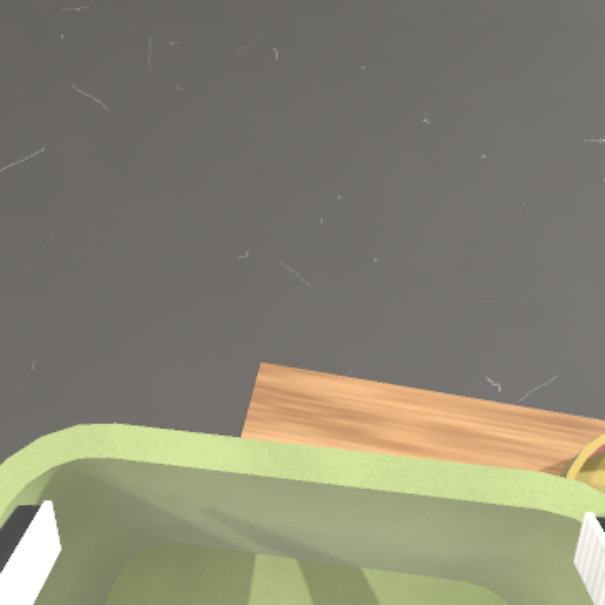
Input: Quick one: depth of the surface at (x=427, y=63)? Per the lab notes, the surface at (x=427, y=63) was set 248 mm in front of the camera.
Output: You said it's 248 mm.
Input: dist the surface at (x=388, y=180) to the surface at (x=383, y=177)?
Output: I get 2 mm.
